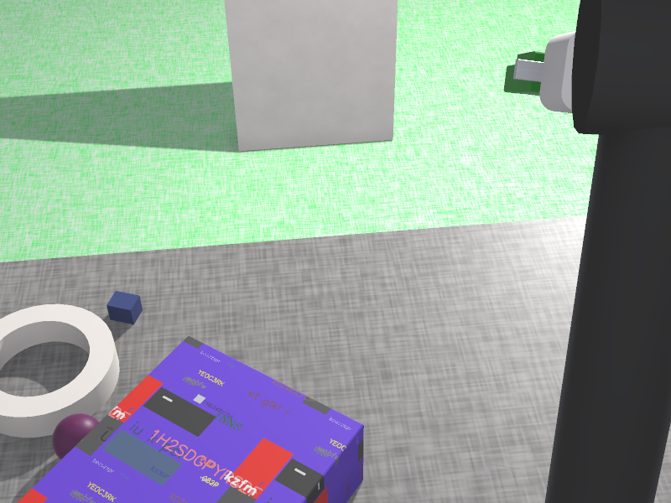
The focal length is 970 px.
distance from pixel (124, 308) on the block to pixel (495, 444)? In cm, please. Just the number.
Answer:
31
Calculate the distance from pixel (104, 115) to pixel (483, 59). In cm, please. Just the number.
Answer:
92.8
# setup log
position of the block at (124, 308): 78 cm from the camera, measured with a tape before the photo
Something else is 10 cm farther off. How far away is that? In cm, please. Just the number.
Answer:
88
